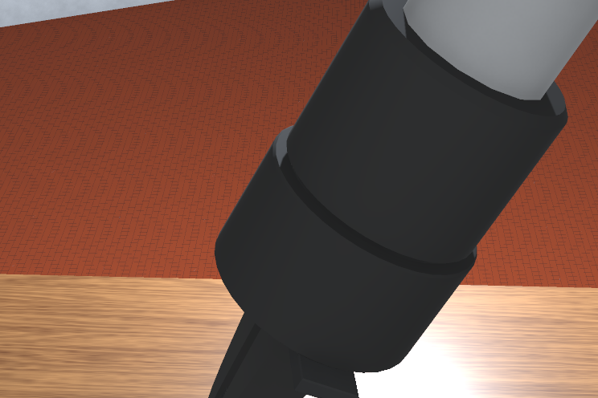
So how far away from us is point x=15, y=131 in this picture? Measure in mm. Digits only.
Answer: 3029
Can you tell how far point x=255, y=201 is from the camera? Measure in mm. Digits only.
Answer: 374
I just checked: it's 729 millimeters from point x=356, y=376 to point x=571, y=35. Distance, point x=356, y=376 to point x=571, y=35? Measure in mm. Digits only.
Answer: 729
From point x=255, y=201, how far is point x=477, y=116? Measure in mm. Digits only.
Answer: 85
